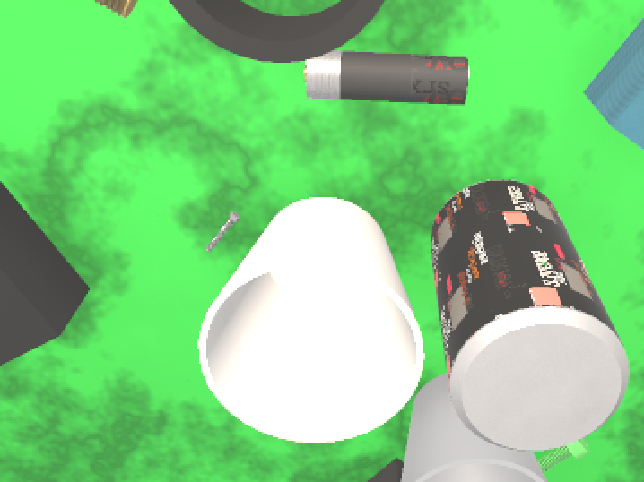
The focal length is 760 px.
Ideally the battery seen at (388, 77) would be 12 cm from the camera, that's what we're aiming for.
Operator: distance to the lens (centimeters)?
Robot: 32.4 cm.
